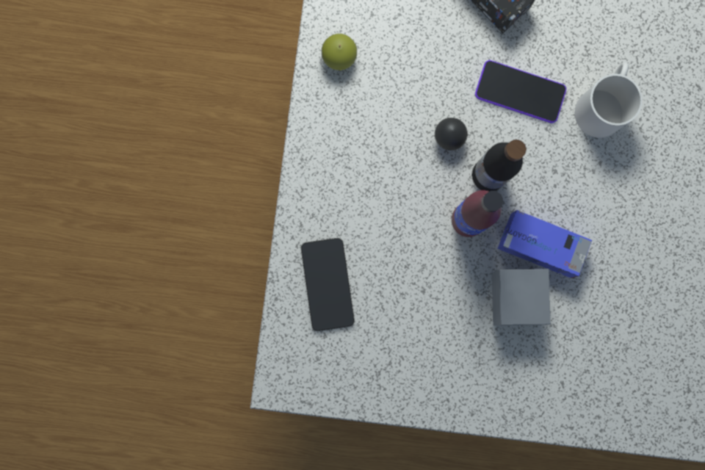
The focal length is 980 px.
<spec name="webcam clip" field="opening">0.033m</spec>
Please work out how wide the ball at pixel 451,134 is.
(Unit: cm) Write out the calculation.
Depth ~ 164.6 cm
Opposite edges: (435, 134), (467, 134)
Size in pixels = 467 - 435 = 32 px
True size = depth * size in pixels / focal length = 164.6 * 32 / 980 = 5.4 cm
